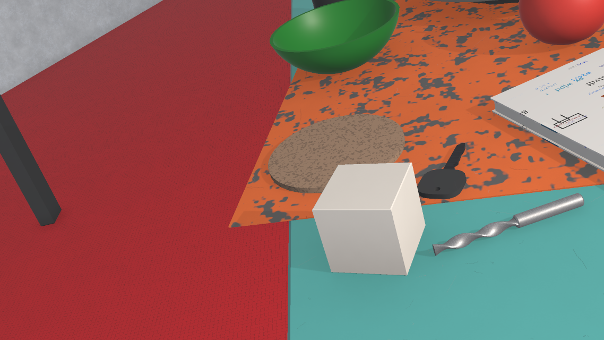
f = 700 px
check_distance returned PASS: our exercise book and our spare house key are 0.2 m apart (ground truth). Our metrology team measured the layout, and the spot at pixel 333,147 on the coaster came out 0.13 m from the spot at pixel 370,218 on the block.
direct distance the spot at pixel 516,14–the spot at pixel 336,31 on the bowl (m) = 0.144
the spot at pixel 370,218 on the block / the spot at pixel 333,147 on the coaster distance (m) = 0.13
